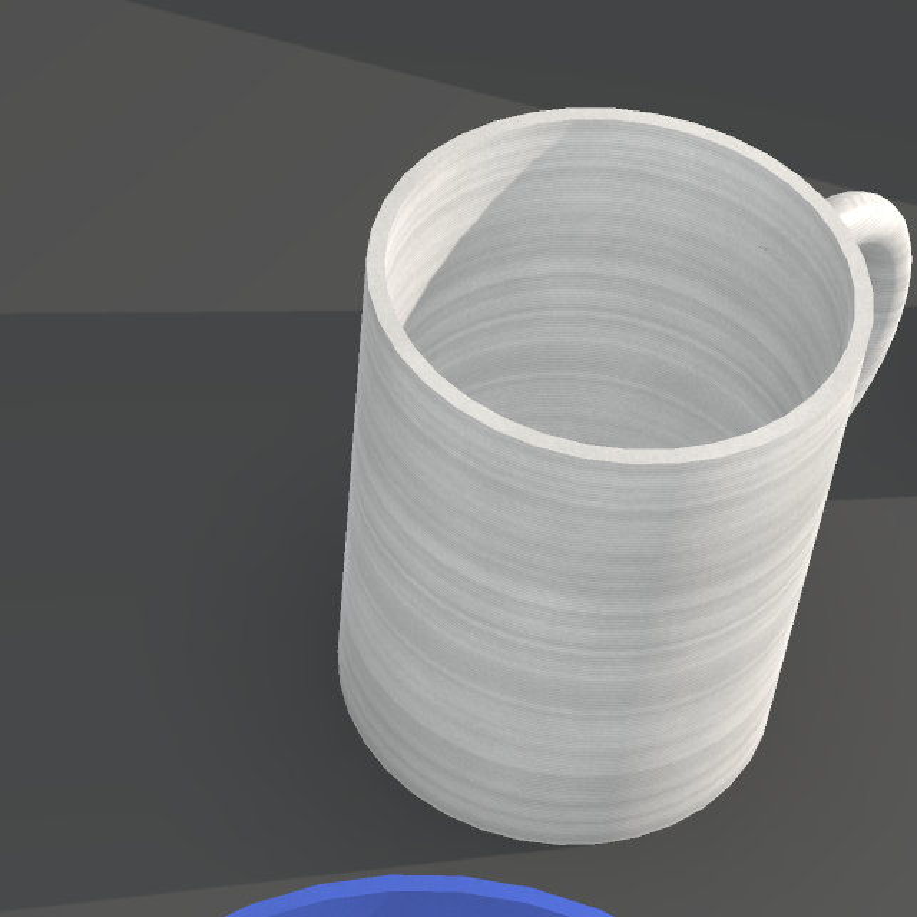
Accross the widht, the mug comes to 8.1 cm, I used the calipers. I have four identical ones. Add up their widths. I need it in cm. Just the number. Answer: 32.4
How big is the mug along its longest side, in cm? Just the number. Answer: 13.1
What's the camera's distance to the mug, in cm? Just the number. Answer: 43.4
